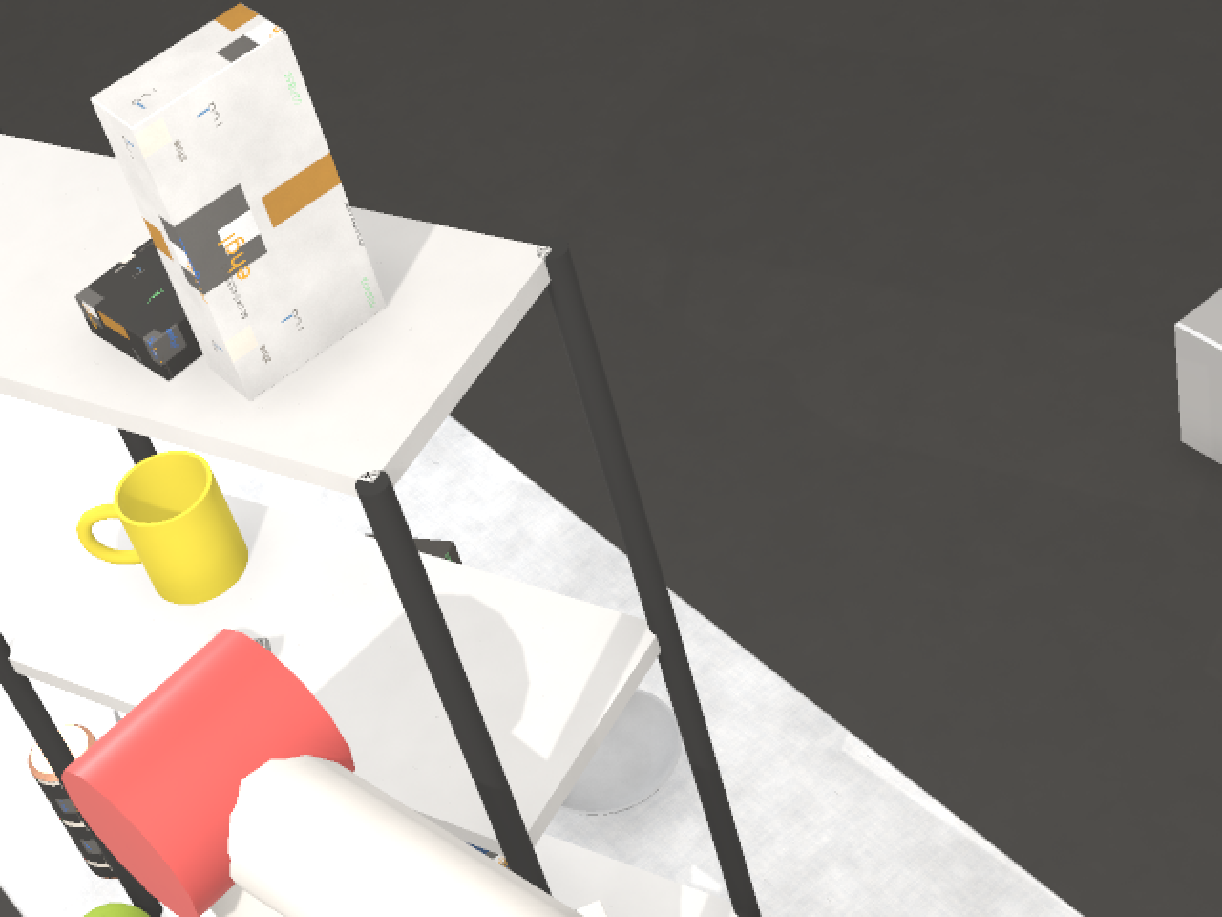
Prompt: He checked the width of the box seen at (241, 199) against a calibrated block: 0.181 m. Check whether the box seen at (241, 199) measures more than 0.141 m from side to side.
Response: Yes.

